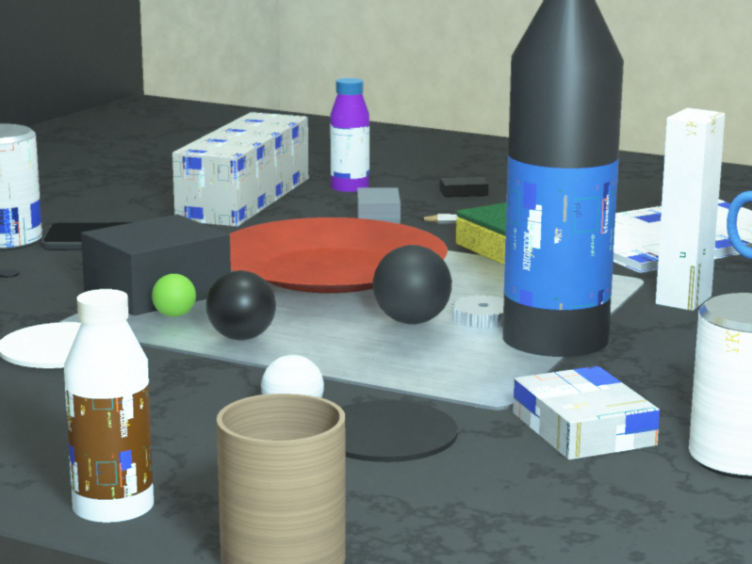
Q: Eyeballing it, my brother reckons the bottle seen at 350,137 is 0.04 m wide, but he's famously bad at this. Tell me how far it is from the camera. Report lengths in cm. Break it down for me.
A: Physical span: about 4.1 cm
Endpoints: (331, 135), (368, 135)
Span in the image = 368 - 331 = 37 px
Focal length: about 1600 px
Depth = focal length * physical span / span in the image = 1600 * 4.1 / 37 = 177.3 cm
